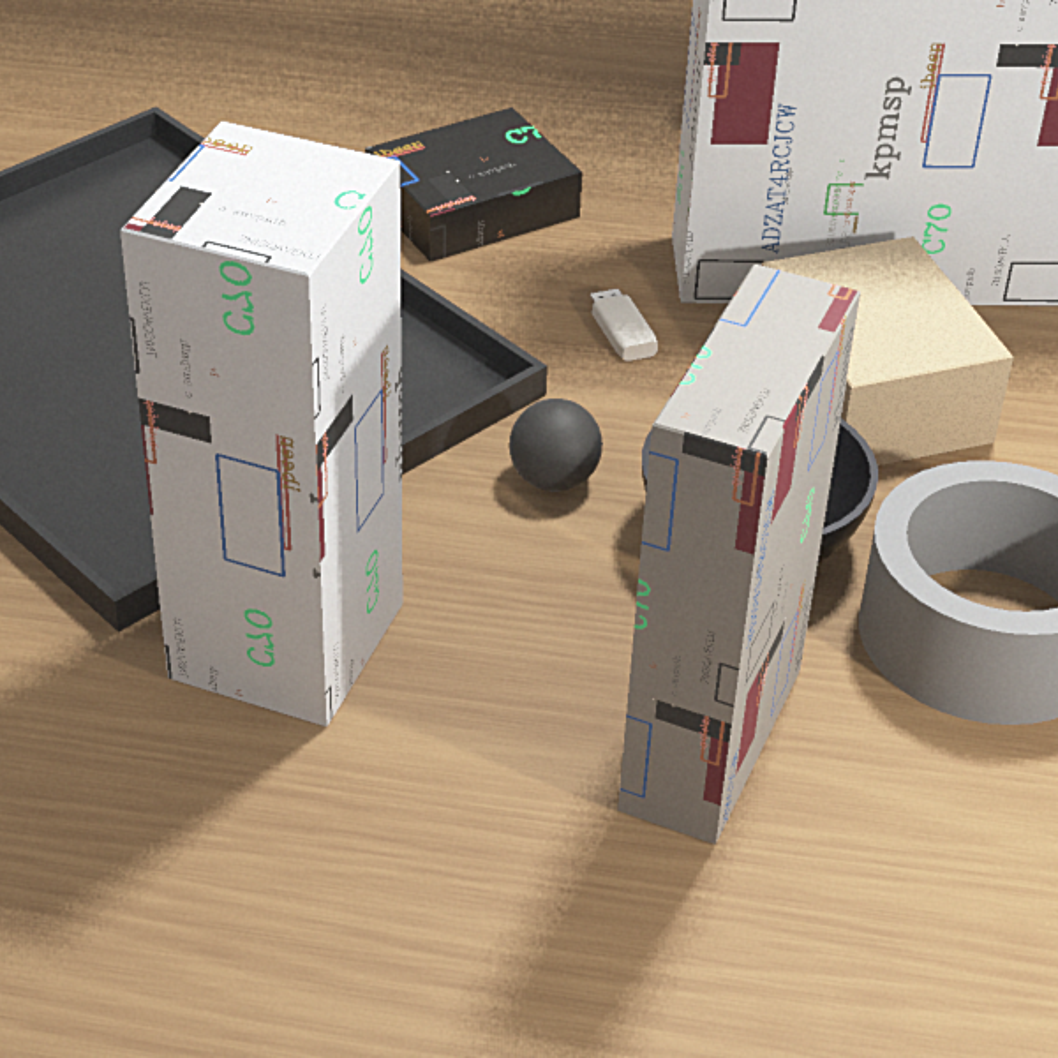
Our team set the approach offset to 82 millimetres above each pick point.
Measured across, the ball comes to 38 millimetres.
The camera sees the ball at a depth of 921 millimetres.
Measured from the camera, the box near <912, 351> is 943 millimetres away.
